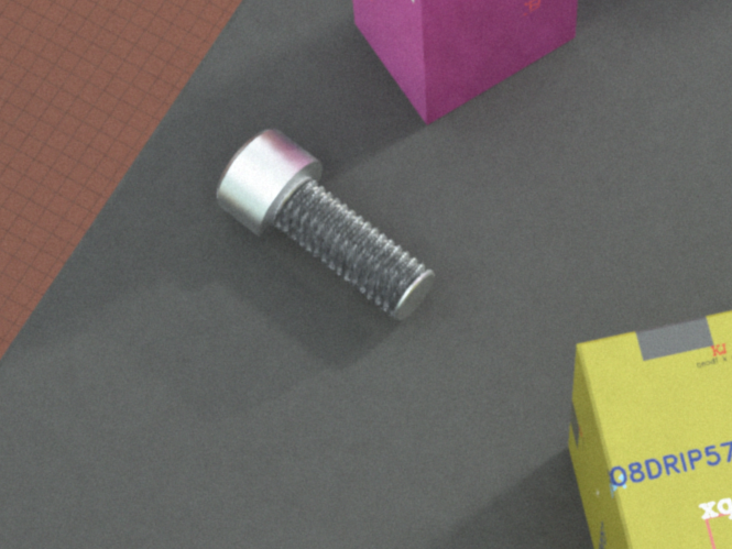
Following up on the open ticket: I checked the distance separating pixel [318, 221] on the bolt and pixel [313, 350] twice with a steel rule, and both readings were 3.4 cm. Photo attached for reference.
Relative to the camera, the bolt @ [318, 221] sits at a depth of 74.6 cm.
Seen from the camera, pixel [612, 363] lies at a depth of 66.6 cm.
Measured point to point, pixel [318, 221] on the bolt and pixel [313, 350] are 3.4 cm apart.
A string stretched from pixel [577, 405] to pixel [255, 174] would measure 10.9 cm.
